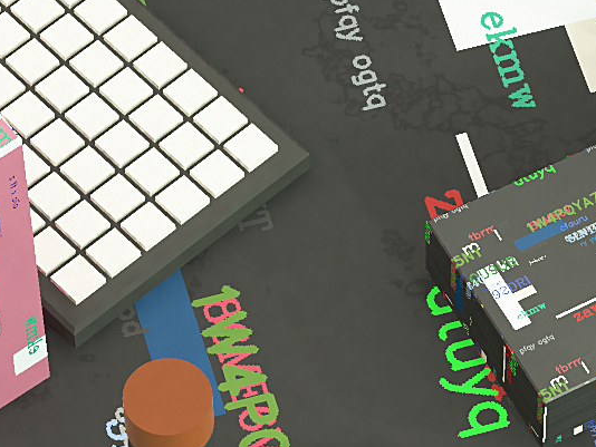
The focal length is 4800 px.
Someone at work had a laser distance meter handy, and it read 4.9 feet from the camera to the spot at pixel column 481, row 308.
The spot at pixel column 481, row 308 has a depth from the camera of 4.9 feet.
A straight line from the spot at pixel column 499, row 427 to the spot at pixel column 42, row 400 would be 0.5 feet long.
